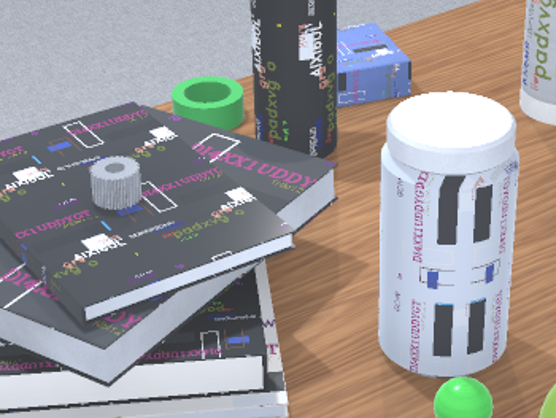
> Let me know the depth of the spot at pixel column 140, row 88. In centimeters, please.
Approximately 255.5 cm.
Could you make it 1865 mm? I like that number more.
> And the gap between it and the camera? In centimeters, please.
The camera is 255.5 cm from the spot at pixel column 140, row 88.
